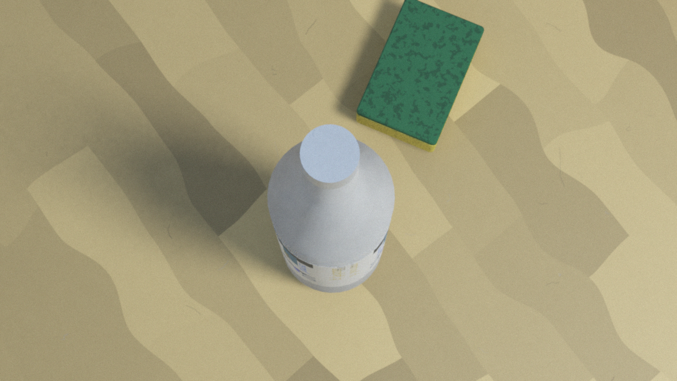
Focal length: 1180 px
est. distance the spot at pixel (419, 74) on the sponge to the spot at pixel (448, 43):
1.3 inches.
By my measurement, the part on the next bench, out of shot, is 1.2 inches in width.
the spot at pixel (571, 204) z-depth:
35.1 inches.
